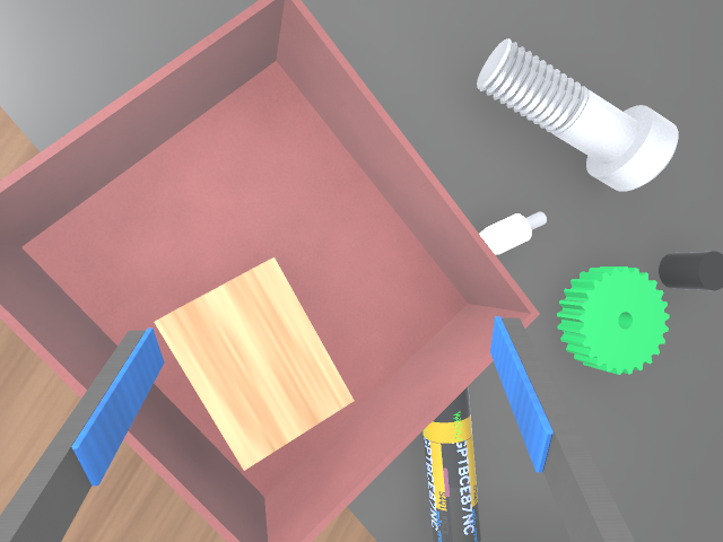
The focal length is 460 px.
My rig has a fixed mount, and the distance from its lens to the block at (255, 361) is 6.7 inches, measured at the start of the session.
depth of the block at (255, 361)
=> 6.7 inches
